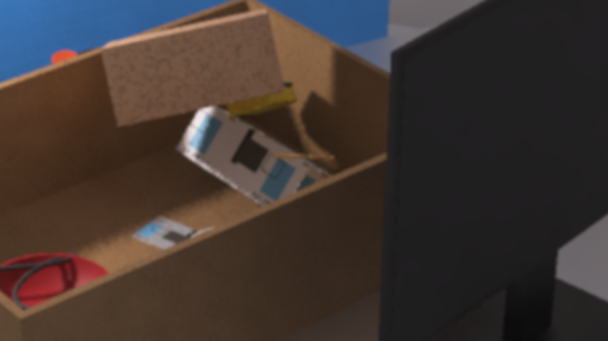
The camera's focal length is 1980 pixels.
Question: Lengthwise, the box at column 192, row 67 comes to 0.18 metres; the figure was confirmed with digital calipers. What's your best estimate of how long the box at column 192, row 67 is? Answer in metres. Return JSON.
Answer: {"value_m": 0.18}

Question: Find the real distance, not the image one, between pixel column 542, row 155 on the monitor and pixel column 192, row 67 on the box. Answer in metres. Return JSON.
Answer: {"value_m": 0.41}

